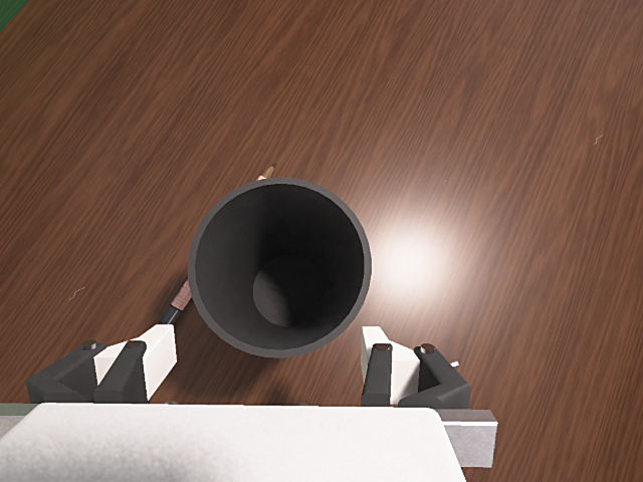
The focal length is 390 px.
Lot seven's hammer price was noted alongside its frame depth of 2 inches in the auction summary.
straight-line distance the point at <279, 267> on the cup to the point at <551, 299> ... 7 inches
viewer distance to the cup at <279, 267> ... 10 inches
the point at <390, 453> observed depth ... 3 inches
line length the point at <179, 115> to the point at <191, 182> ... 2 inches
